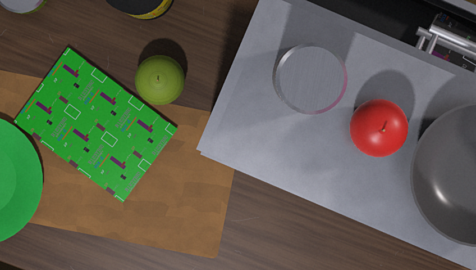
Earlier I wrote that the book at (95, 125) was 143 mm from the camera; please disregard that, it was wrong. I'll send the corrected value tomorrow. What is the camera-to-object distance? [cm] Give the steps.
Actual span ≈ 21.1 cm
Edge pixels: (41, 84), (150, 165)
Span in the image = sqrt((150 - 41)^2 + (165 - 84)^2) = 136 px
Focal length ≈ 970 px
Distance = focal length * actual span / span in the image = 970 * 21.1 / 136 = 150.5 cm
